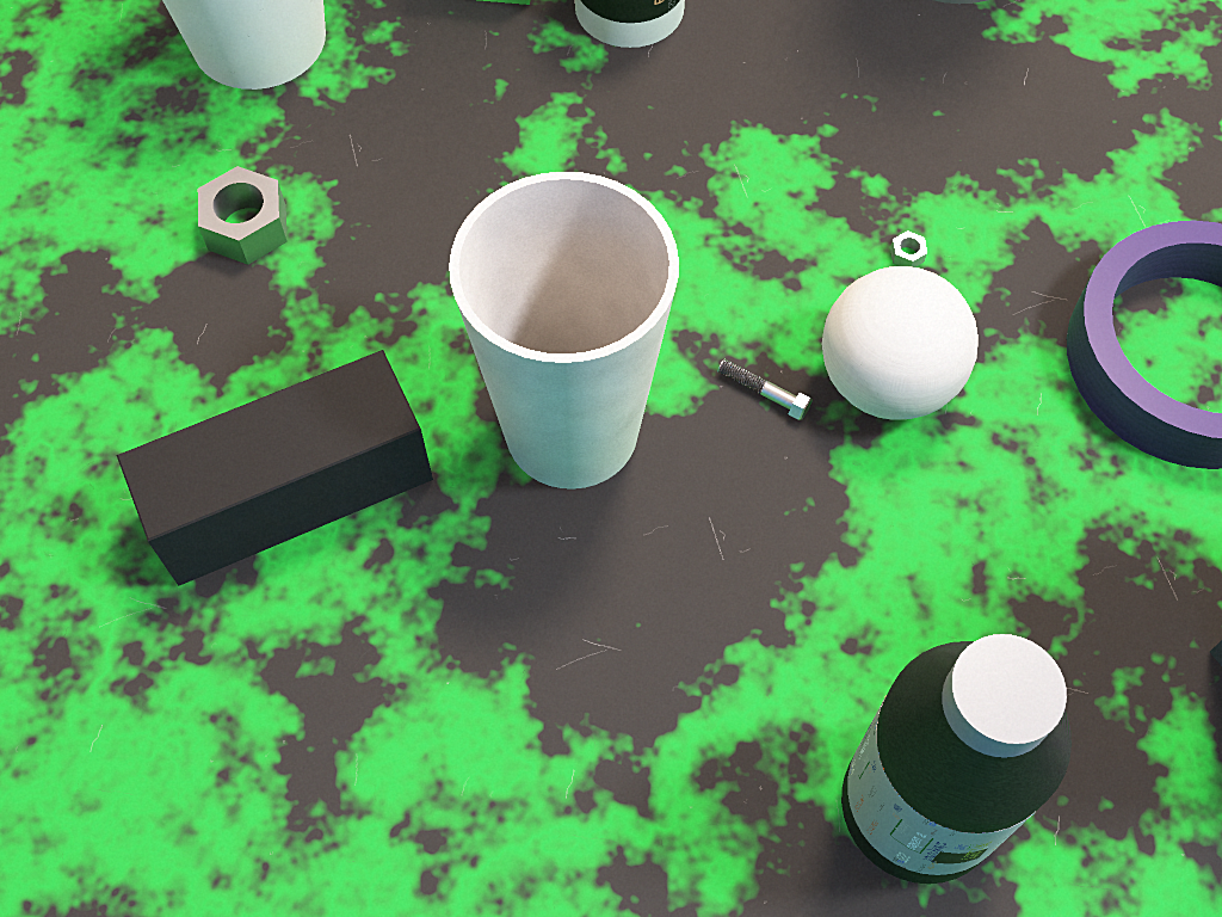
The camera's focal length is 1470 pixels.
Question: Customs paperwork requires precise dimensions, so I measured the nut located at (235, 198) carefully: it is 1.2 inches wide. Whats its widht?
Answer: 1.2 inches

